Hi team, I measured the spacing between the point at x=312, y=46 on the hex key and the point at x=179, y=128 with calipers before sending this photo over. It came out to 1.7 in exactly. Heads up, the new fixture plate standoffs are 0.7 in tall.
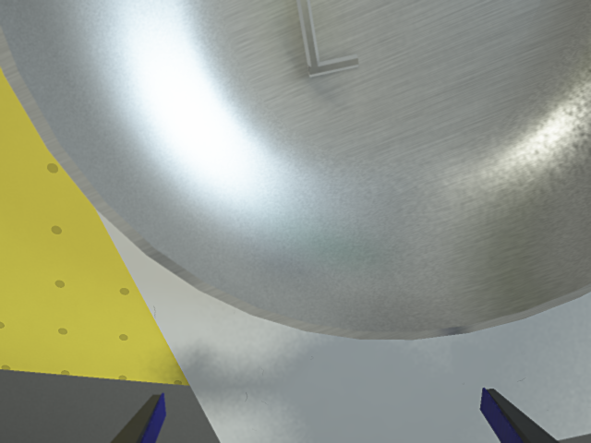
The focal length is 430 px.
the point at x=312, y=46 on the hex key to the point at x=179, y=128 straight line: 1.7 in
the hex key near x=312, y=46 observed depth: 4.7 in
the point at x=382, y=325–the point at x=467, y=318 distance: 1 in
